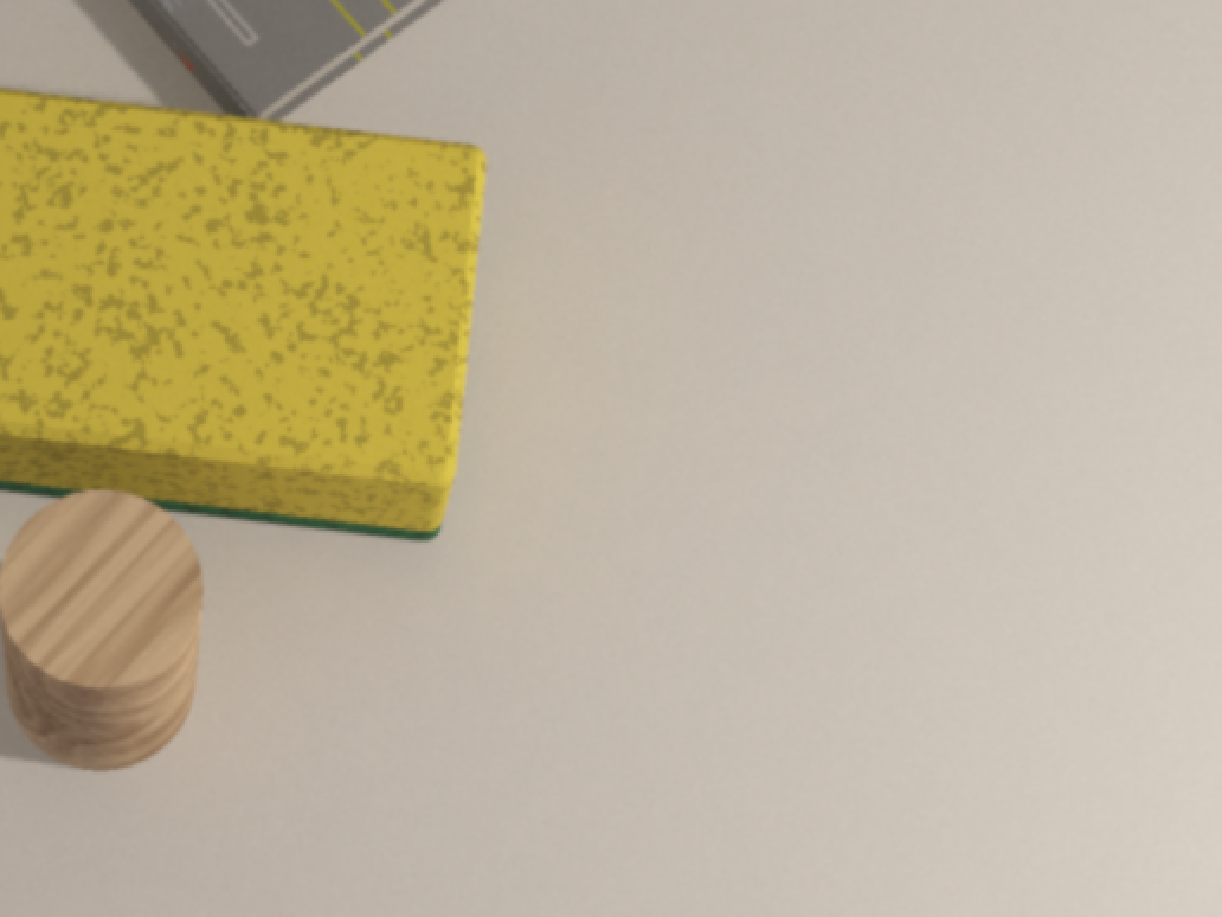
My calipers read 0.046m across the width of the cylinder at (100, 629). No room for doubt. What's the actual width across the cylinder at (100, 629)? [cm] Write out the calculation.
True size ≈ 4.6 cm (as stated)
There's nothing to calculate: the width is 4.6 cm.
